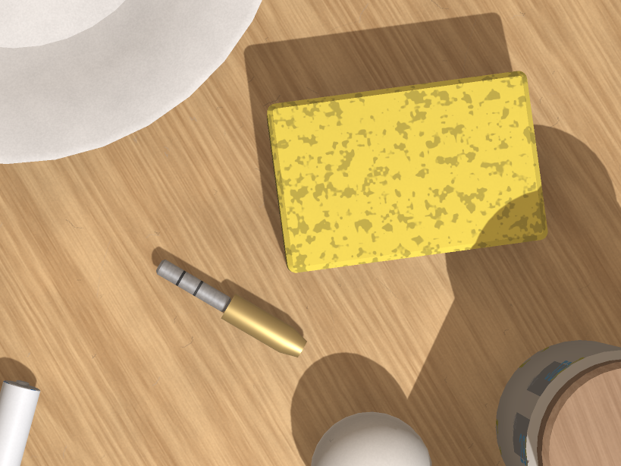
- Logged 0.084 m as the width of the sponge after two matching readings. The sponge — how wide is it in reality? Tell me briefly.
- 0.084 m wide.
